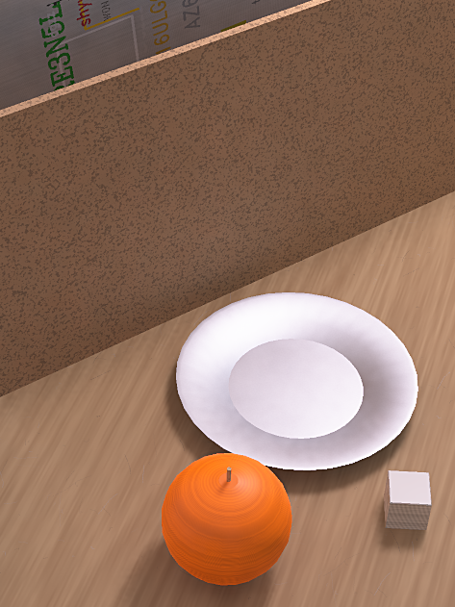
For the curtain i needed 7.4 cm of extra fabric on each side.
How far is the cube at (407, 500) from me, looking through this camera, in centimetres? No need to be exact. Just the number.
84
